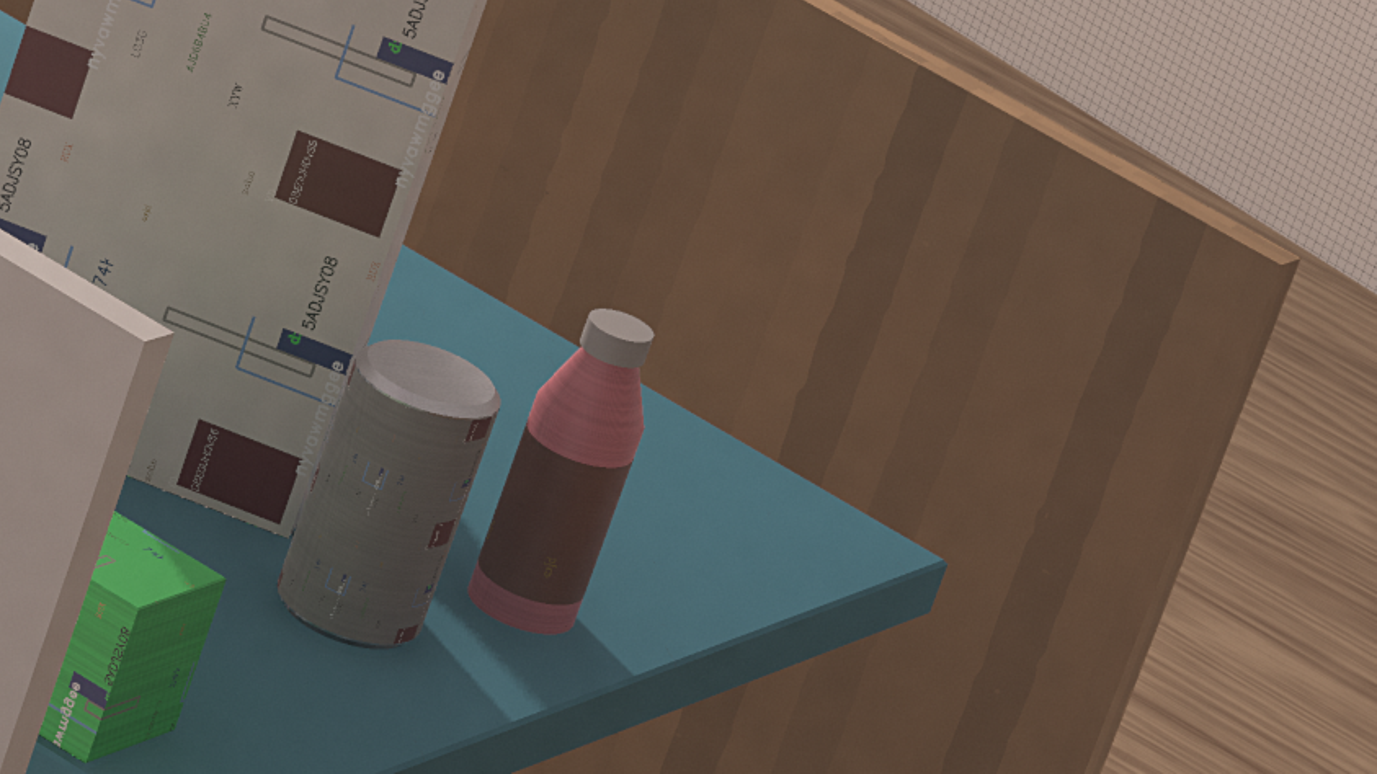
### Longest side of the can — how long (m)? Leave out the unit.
0.13

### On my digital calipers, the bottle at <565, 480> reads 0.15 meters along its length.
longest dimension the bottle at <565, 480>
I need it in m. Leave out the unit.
0.15

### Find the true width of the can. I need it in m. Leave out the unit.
0.07

